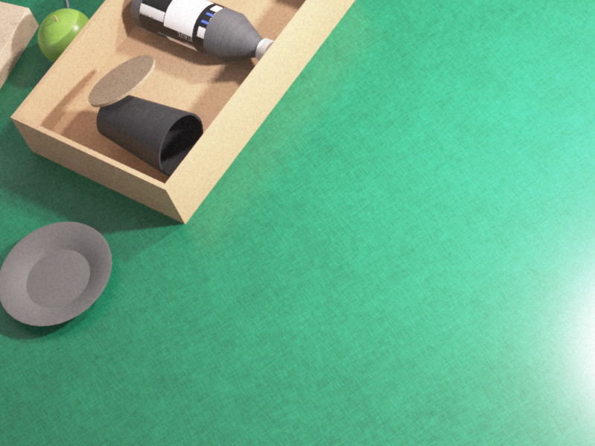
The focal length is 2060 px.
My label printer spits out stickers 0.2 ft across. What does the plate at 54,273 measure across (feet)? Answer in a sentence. The physical width of the plate at 54,273 comes out to 0.5 ft.
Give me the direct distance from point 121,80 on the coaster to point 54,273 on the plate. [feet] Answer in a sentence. Measured point to point, point 121,80 on the coaster and point 54,273 on the plate are 0.8 ft apart.
